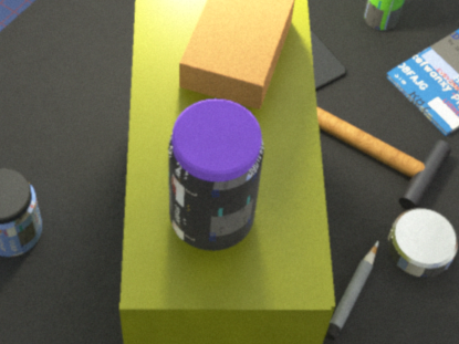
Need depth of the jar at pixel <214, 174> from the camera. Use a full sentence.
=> Along the camera's viewing axis, the jar at pixel <214, 174> is 72cm out.
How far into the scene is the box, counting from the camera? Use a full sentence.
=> Measured from the camera, the box is 91.6cm away.
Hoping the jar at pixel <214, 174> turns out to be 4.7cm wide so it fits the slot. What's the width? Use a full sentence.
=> Width-wise, the jar at pixel <214, 174> comes in at 7.3cm.
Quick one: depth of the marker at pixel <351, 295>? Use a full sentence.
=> The z-distance from the camera to the marker at pixel <351, 295> is 116.2cm.
